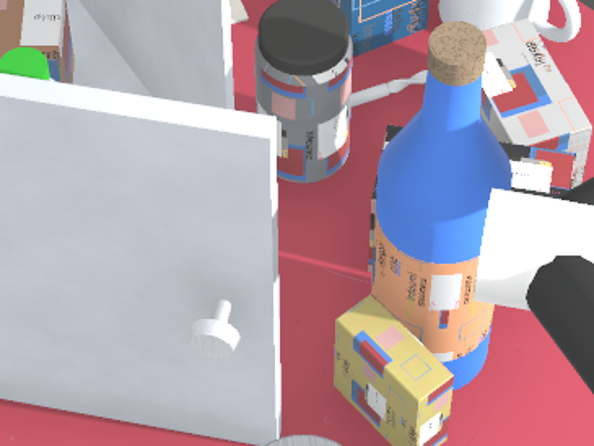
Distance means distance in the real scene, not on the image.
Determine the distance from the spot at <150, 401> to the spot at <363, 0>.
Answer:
33cm.
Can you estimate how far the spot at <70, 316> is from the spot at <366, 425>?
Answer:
21.1cm.
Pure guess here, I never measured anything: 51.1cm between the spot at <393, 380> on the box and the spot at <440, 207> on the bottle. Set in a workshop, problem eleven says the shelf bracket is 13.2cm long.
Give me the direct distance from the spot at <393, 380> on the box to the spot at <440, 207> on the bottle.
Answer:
12.9cm.
